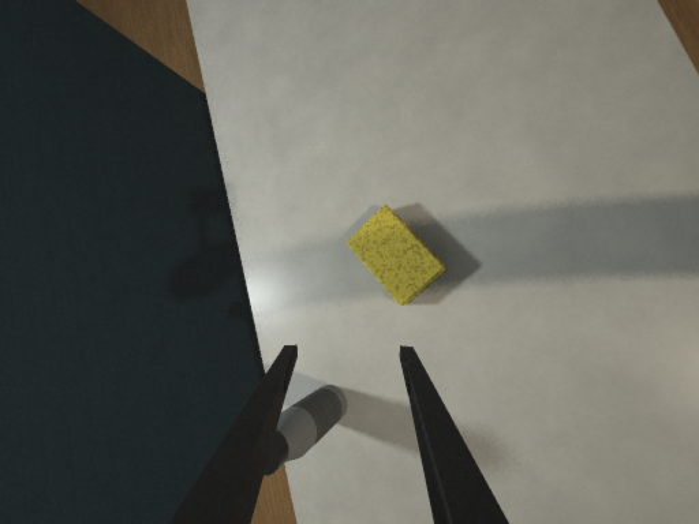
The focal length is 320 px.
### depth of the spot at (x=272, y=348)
40.6 cm

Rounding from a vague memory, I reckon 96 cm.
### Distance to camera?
40.6 cm

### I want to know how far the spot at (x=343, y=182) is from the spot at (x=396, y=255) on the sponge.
12.3 cm

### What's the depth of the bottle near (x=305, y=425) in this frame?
28.3 cm

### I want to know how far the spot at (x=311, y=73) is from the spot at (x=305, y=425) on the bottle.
41.8 cm

